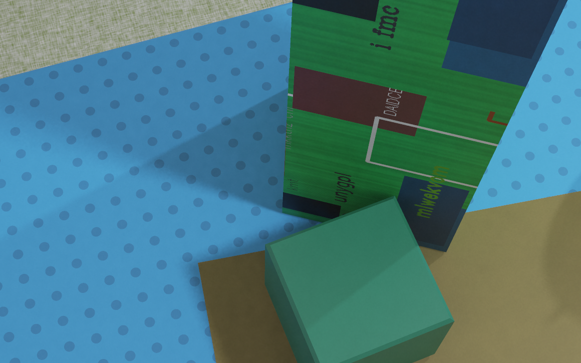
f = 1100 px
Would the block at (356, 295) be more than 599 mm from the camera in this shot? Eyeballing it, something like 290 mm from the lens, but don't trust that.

No.

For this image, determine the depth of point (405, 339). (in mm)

390 mm.

